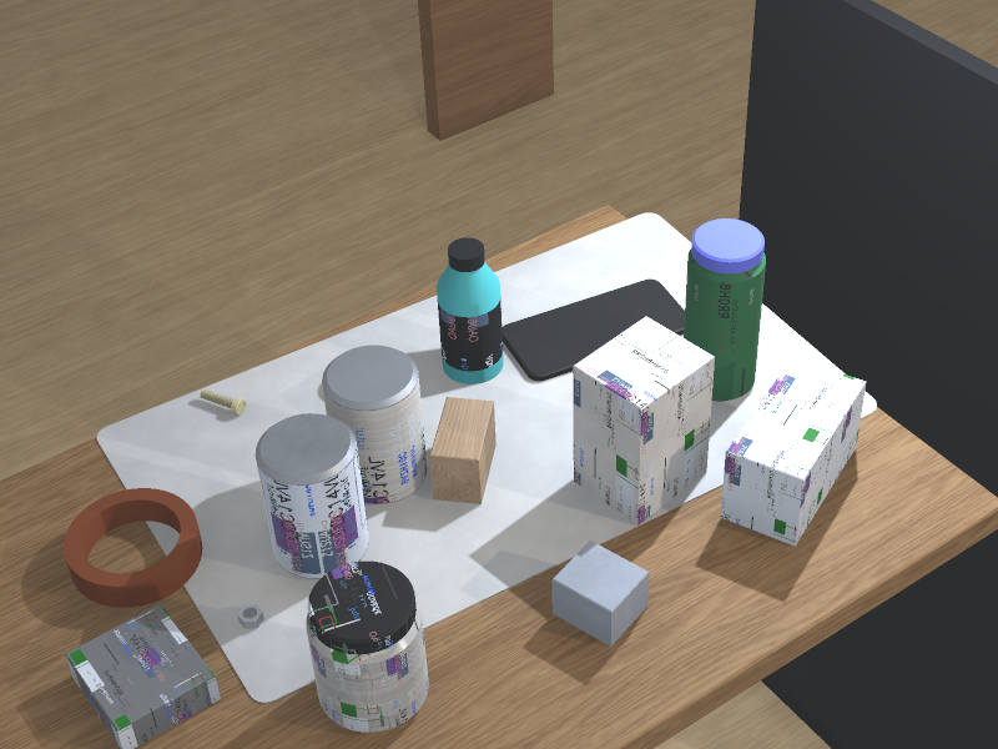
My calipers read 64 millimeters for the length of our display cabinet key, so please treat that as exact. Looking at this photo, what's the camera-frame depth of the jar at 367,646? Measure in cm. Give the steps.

True size ≈ 11.7 cm
Edges: (356, 562), (377, 730)
Size in pixels = √((377 − 356)² + (730 − 562)²) = 169 px
Focal length ≈ 1620 px
Distance = focal length × true size ÷ size in pixels = 1620 × 11.7 ÷ 169 = 112.2 cm
